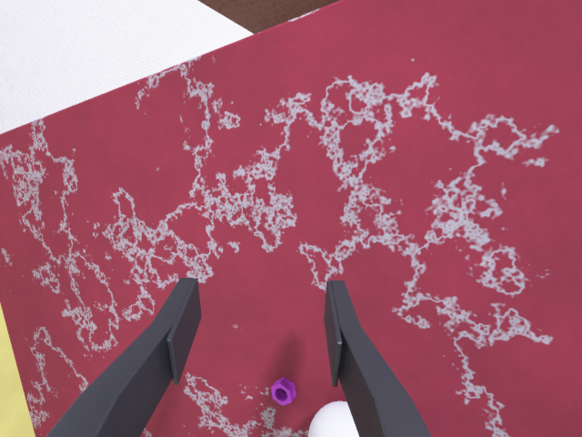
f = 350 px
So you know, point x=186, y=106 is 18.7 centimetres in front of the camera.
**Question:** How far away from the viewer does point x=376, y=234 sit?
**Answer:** 15.5 centimetres.

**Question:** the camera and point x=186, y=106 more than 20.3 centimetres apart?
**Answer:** No.

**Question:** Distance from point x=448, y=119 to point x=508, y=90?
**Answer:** 2.1 centimetres.

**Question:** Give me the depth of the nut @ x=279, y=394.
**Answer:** 18.9 centimetres.

